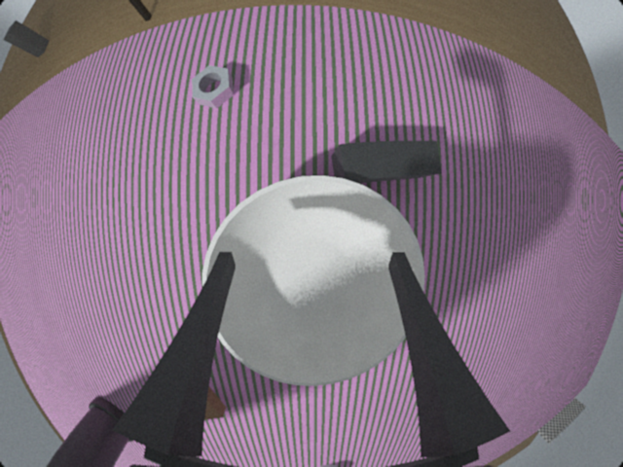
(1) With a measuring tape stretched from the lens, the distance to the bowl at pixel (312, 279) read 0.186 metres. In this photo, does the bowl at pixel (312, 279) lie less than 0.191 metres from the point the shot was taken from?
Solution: Yes
